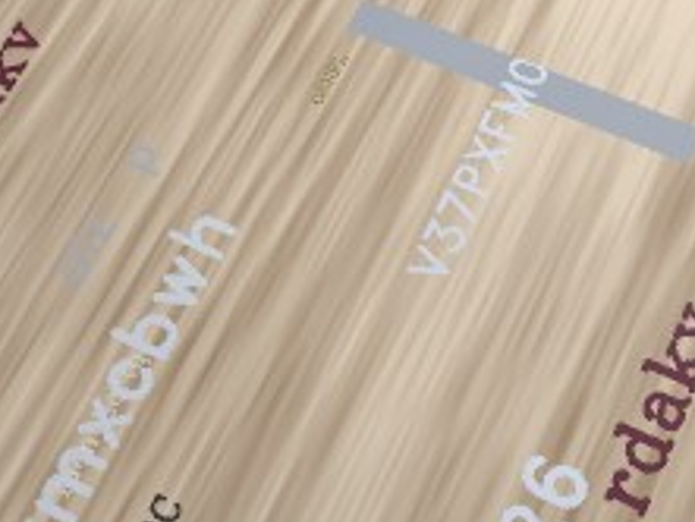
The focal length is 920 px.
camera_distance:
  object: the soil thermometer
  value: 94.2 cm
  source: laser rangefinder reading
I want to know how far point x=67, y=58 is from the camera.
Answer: 21.4 cm
